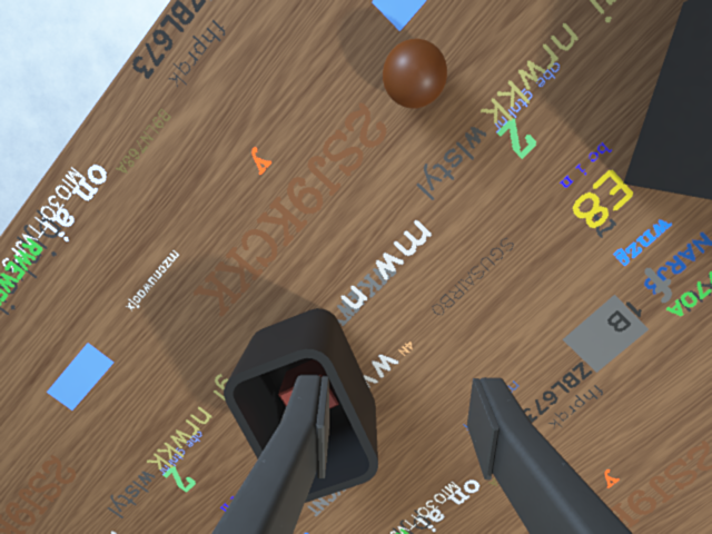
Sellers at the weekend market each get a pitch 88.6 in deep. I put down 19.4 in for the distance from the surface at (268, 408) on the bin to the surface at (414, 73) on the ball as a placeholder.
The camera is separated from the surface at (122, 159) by 12.5 in.
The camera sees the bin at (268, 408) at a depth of 13.1 in.
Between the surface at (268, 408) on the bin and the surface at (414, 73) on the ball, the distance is 9.7 in.
